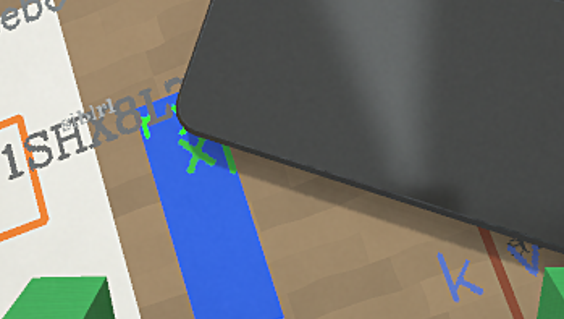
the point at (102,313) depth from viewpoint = 96 mm
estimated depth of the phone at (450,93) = 154 mm
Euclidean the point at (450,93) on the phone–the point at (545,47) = 29 mm
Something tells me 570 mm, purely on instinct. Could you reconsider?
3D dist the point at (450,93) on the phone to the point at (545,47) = 29 mm
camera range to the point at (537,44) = 150 mm
